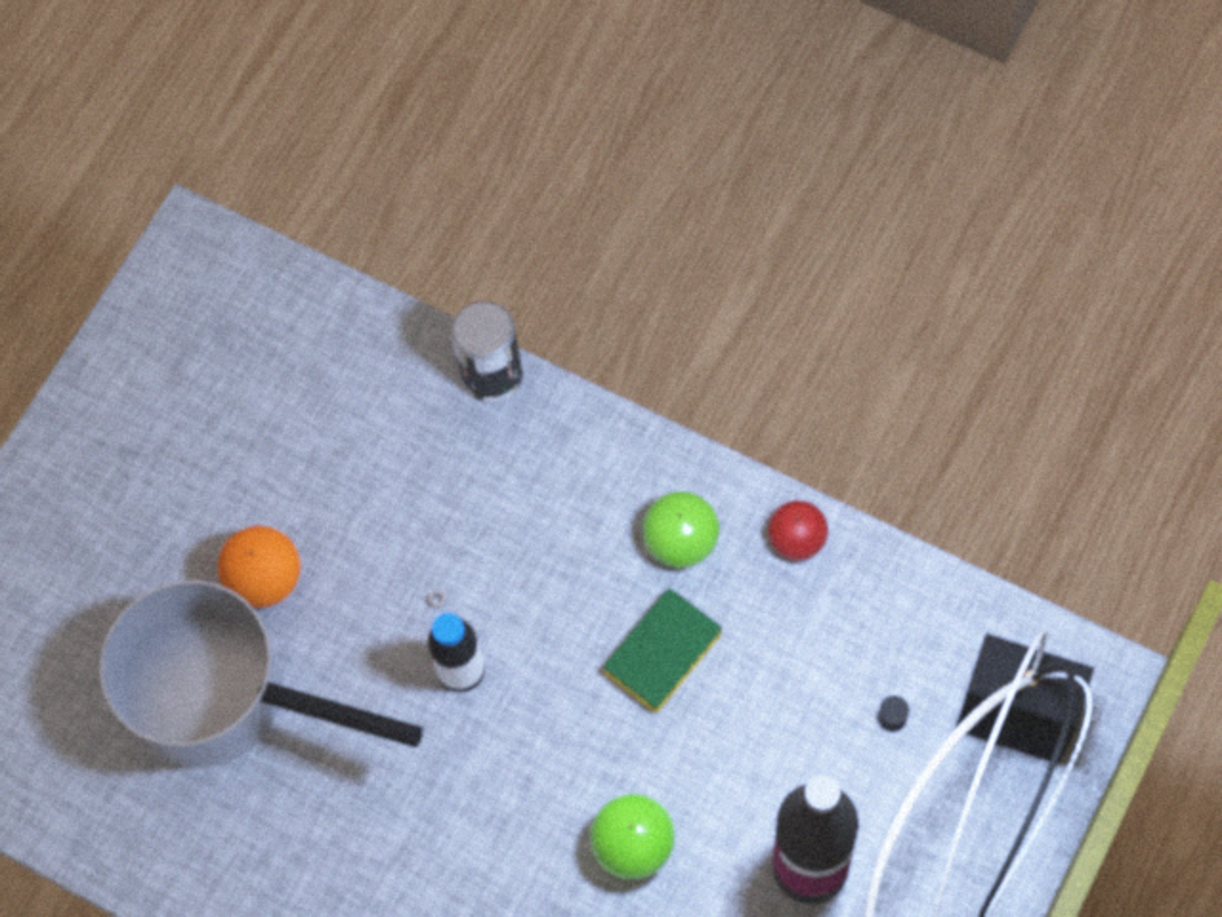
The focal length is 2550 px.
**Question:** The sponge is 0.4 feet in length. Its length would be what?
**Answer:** 0.4 feet

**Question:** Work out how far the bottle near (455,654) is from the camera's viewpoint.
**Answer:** 9.1 feet

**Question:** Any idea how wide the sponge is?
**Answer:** 0.3 feet

